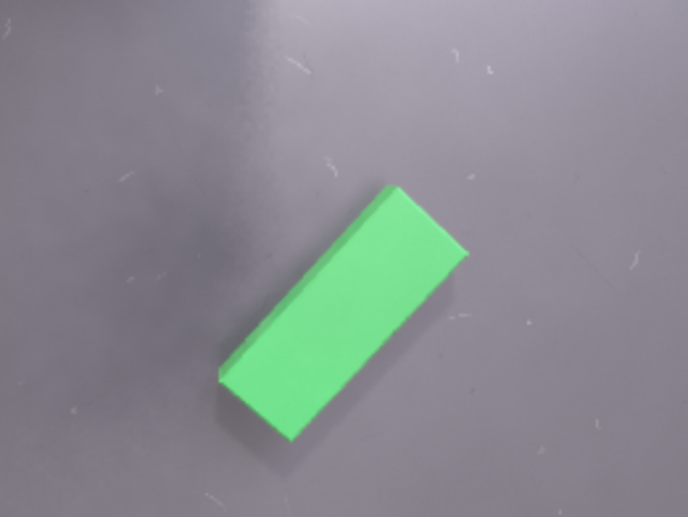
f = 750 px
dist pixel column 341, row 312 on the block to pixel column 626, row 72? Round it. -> 3 in
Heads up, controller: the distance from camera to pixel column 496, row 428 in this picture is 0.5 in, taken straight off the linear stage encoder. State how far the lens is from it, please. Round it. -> About 8 in, going by the photo. Is 0.5 in a typo?
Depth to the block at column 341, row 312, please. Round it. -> 7 in
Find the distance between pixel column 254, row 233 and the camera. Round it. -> 7 in
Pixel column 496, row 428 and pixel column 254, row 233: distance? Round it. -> 3 in
